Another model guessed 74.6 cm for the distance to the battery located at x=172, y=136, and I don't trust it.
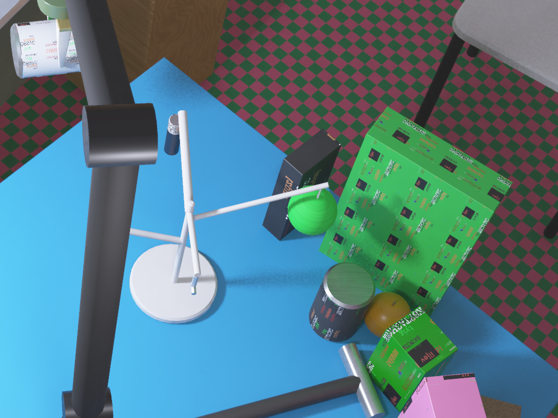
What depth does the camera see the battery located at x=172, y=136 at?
168.9 cm
